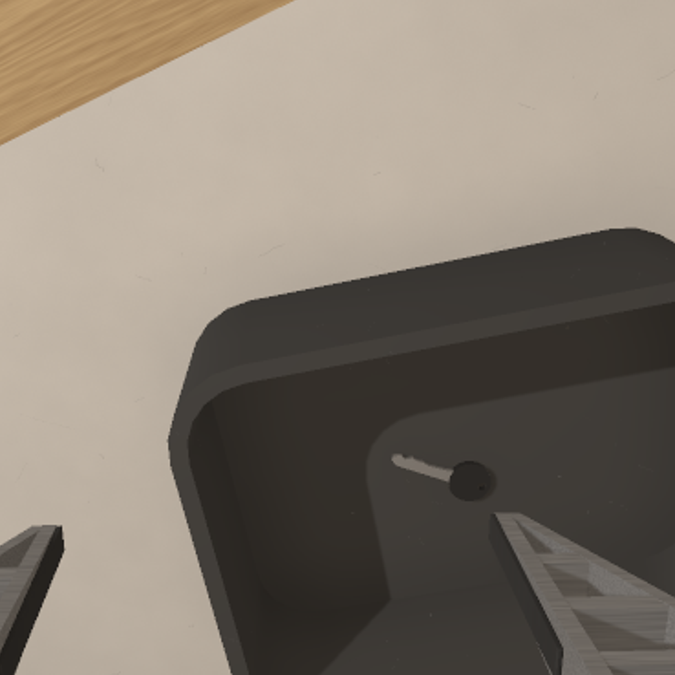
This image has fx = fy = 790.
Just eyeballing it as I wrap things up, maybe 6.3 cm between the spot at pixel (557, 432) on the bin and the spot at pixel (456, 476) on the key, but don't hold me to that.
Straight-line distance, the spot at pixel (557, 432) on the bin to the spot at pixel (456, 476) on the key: 5 cm.
